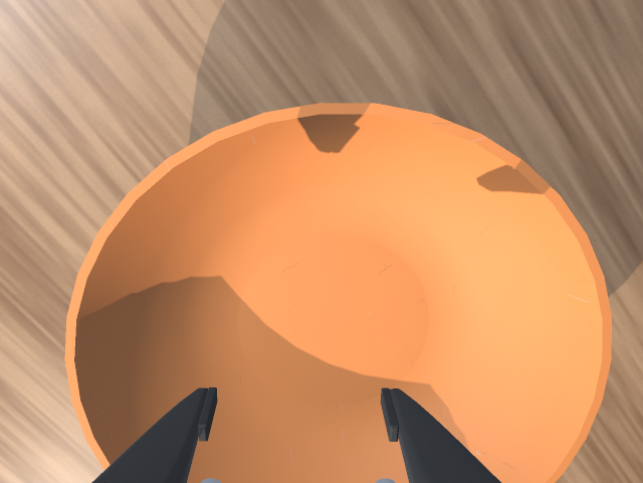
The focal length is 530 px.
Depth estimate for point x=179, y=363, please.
It's roughly 0.204 meters from the lens.
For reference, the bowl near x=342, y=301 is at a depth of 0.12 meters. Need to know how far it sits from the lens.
0.12 meters, as you mentioned.
